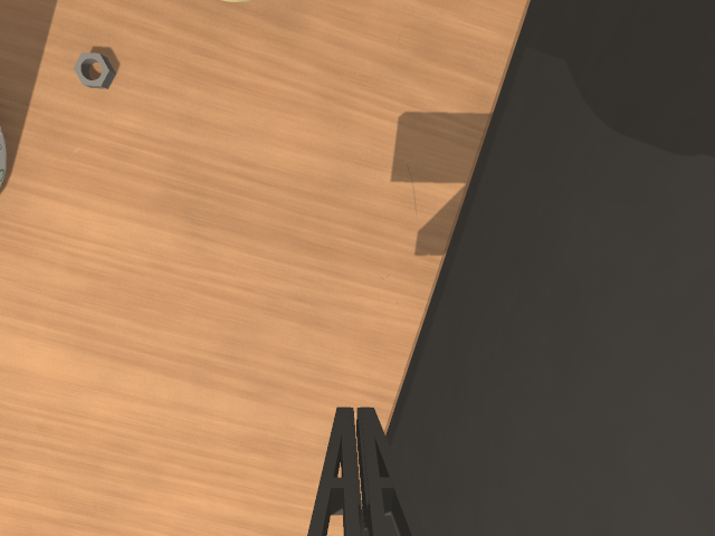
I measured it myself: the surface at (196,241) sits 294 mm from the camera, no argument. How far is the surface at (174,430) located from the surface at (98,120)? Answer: ~210 mm.
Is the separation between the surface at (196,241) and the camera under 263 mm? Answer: No.
